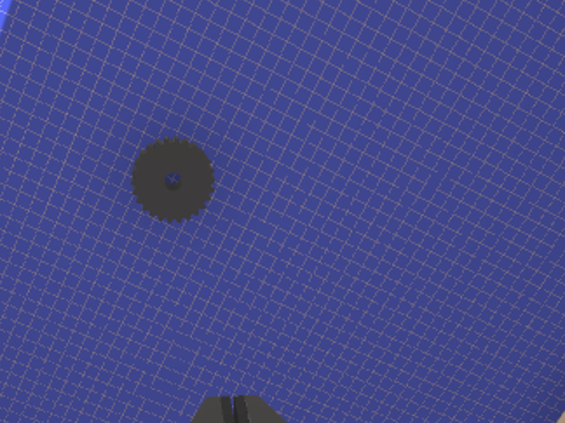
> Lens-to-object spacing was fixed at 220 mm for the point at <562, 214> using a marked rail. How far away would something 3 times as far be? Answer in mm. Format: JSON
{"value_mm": 660}
